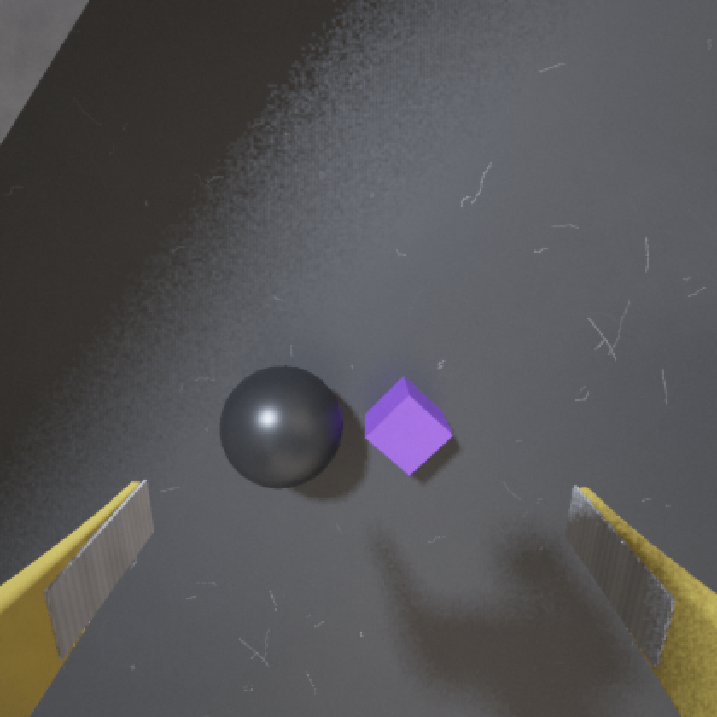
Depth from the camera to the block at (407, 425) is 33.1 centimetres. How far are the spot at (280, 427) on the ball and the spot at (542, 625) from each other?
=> 35.5 centimetres.
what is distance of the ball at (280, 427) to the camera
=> 28.9 centimetres.
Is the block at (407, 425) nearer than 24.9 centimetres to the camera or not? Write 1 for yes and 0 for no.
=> 0
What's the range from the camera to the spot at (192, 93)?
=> 31.7 centimetres.
